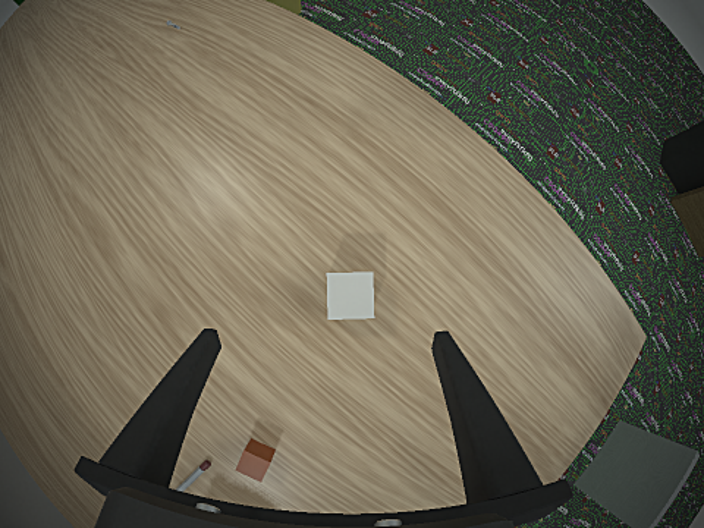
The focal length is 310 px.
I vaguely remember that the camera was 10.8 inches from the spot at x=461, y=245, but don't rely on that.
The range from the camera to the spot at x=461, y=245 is 10.6 inches.
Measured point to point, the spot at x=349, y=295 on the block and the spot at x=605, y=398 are 13.2 inches apart.
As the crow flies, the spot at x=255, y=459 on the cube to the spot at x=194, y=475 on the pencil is 3.4 inches.
